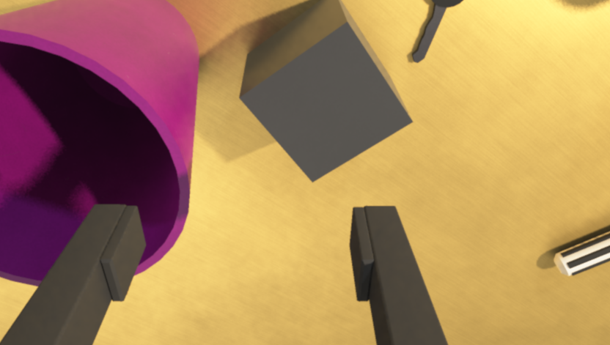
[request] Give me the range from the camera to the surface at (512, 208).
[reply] About 291 mm.
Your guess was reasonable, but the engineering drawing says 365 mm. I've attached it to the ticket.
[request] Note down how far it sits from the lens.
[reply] 365 mm.
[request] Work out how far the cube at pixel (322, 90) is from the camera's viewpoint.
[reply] About 234 mm.
